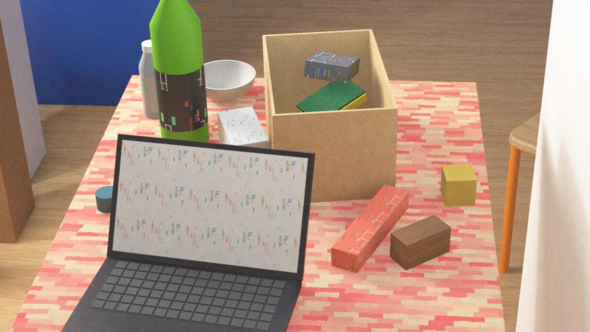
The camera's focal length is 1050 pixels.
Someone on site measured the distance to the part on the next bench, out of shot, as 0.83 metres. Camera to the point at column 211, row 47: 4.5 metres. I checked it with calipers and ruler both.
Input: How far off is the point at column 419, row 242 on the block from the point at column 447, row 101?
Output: 0.53 metres
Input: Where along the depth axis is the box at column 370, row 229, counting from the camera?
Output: 1.65 metres
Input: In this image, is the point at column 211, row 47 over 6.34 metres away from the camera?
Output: nope
